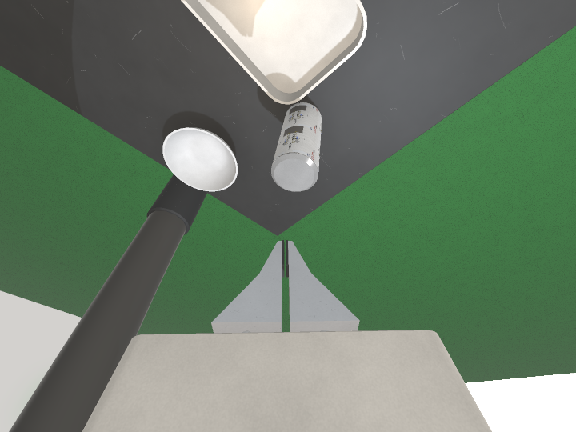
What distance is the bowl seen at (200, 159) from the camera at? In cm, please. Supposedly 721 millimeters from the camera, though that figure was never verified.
Approx. 45.6 cm
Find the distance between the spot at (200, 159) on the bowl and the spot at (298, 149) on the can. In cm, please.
Approx. 23.7 cm
